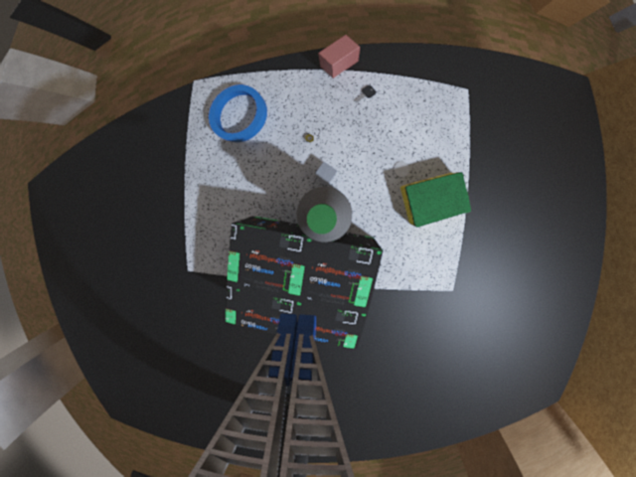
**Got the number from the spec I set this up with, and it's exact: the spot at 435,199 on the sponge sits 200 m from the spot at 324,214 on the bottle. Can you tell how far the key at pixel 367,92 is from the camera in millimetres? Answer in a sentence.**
Its depth is about 367 millimeters.

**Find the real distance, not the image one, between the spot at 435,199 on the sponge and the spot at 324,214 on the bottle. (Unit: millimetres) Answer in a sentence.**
About 205 millimeters, going by the photo. Is 200 m a typo?

